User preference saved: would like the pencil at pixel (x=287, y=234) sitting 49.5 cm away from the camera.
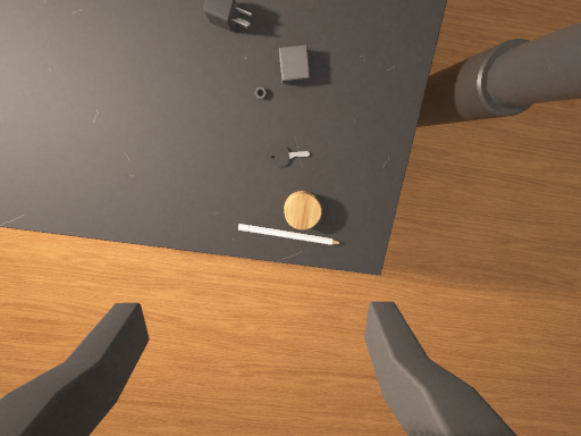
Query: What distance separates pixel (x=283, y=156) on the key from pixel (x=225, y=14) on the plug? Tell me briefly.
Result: That's roughly 17 cm.
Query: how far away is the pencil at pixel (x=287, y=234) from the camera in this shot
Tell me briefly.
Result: Approximately 41.9 cm.
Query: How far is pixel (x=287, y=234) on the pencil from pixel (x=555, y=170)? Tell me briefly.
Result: I'd say 116.4 cm.
